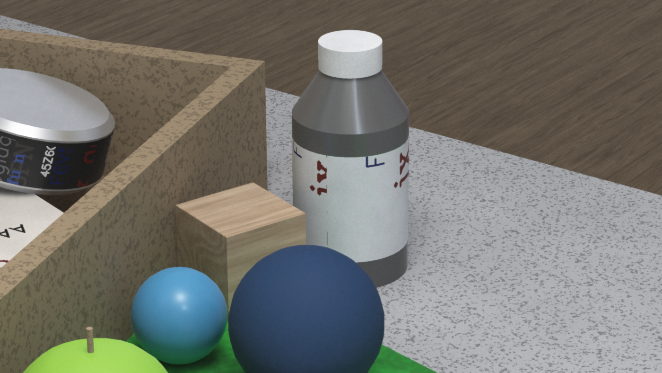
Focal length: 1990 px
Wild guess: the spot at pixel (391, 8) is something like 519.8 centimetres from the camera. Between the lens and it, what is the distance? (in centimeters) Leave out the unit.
419.9

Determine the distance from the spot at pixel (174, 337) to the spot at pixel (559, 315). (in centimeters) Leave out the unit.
18.7

